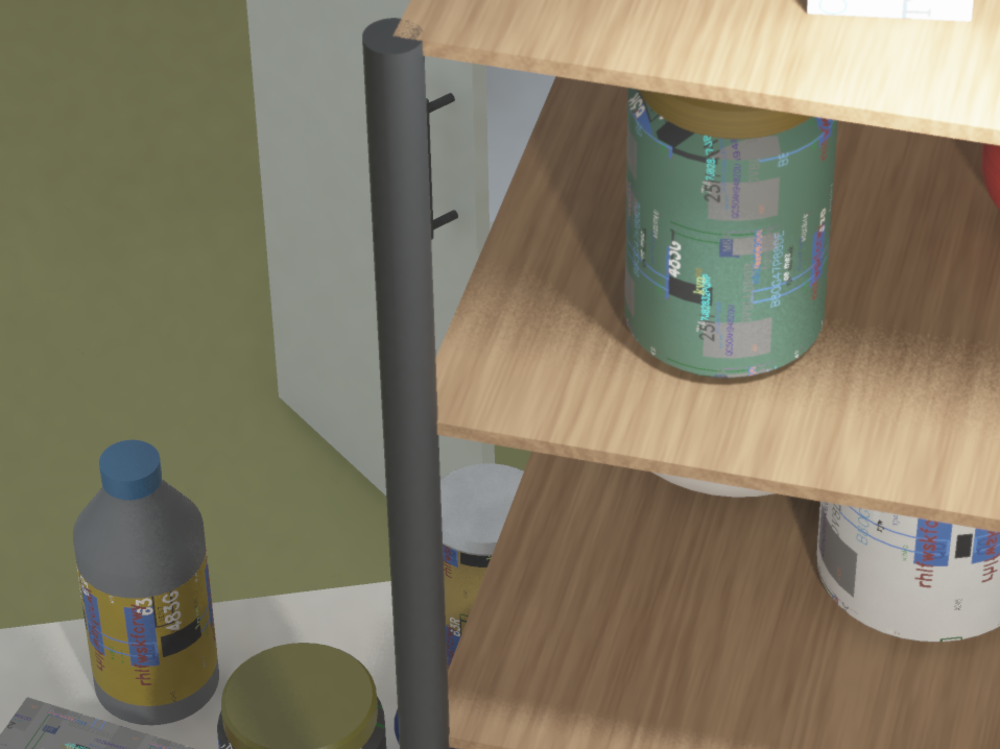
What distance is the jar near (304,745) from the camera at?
1.54 metres
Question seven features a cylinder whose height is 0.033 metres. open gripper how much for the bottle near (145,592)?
0.06 metres
